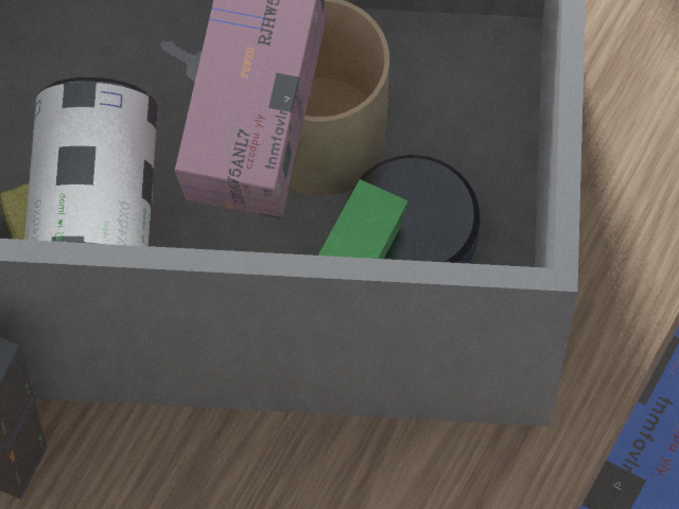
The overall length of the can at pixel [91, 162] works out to 0.3ft.
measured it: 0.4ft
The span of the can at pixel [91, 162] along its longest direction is 0.4ft.
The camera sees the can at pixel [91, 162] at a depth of 7ft.
